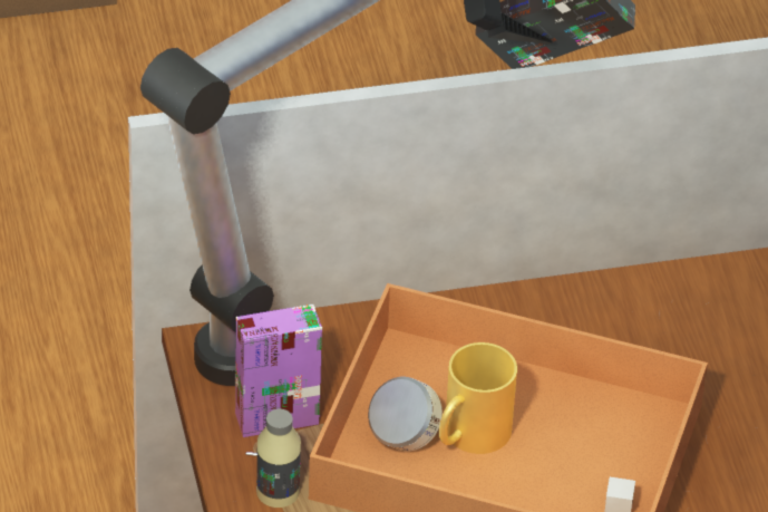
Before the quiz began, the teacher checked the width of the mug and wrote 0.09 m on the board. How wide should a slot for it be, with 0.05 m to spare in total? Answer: 0.14 m
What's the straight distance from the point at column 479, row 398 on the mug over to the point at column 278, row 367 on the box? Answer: roughly 0.27 m
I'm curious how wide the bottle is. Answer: roughly 0.05 m
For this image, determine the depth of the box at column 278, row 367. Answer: roughly 5.03 m
